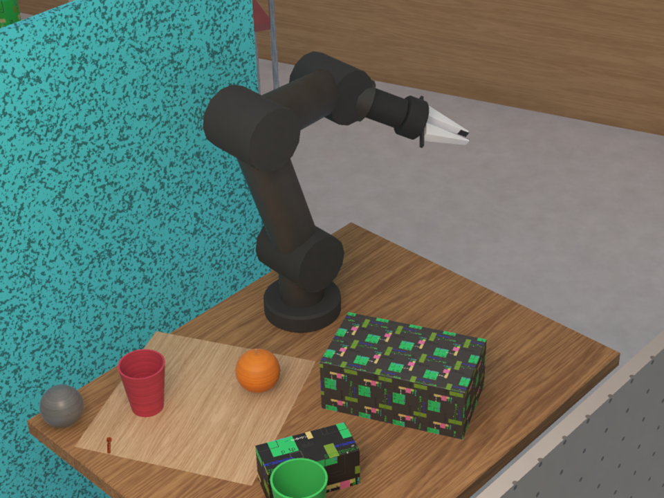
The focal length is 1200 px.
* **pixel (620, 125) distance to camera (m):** 3.9
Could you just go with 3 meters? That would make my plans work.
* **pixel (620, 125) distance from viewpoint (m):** 3.9
